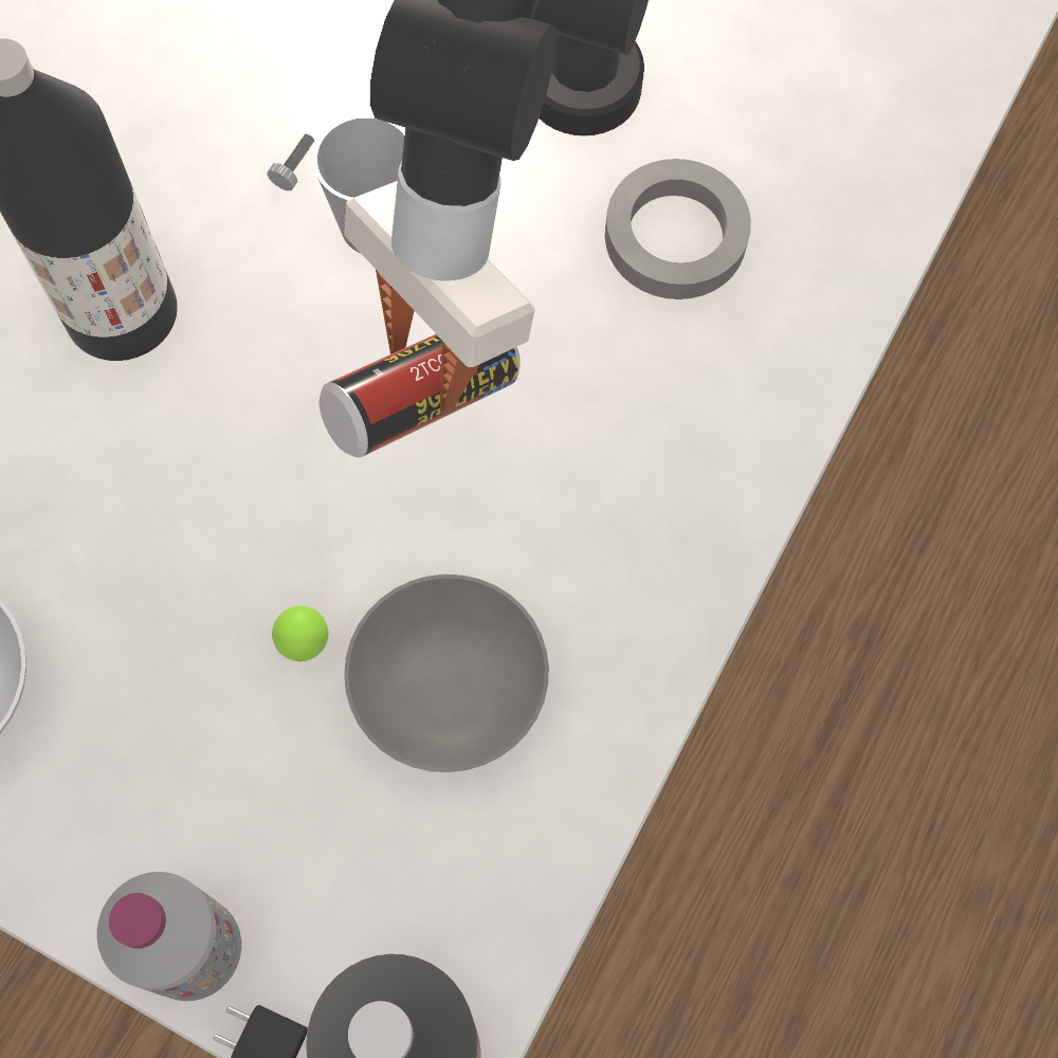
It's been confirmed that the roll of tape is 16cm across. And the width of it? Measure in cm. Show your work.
True size ≈ 16.0 cm, as given
So the width is 16.0 cm.
